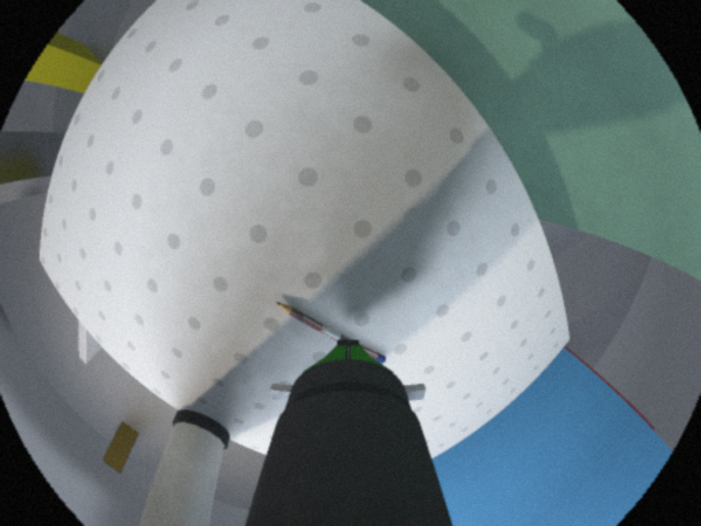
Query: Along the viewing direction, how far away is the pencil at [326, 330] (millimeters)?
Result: 191 mm.
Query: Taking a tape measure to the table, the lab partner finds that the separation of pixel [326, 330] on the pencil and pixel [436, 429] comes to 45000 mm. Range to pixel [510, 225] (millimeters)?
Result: 192 mm.
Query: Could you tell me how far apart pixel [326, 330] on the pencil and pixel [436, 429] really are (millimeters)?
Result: I think there's been a mix-up: it looks like 284 mm, not 45000 mm.
